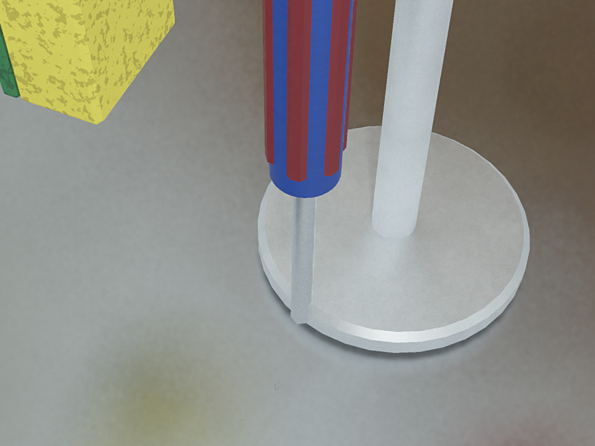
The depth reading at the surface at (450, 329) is 16.5 inches.
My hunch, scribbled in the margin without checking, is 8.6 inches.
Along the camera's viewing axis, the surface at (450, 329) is 16.5 inches out.
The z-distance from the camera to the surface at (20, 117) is 19.8 inches.
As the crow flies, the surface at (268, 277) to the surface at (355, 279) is 1.5 inches.
